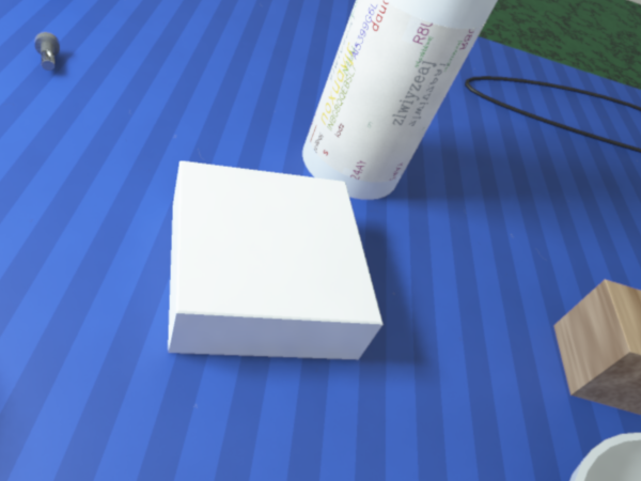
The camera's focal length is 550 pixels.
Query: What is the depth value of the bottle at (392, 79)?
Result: The camera sees the bottle at (392, 79) at a depth of 29 centimeters.
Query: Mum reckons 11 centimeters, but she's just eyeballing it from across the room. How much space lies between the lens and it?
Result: The depth of the bottle at (392, 79) is 29 centimeters.
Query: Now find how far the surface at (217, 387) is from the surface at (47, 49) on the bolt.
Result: The 3D distance between the surface at (47, 49) on the bolt and the surface at (217, 387) comes to 24.8 centimeters.
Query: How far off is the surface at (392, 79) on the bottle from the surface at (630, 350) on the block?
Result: Between the surface at (630, 350) on the block and the surface at (392, 79) on the bottle, the distance is 17.3 centimeters.
